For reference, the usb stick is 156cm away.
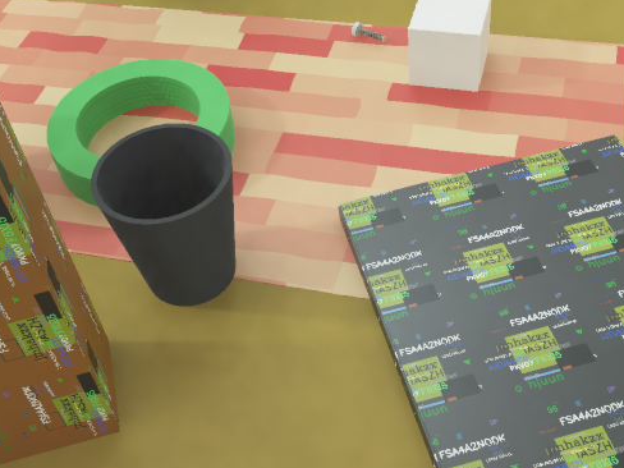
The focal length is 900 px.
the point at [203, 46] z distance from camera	62cm
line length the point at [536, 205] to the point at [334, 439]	17cm
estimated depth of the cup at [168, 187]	47cm
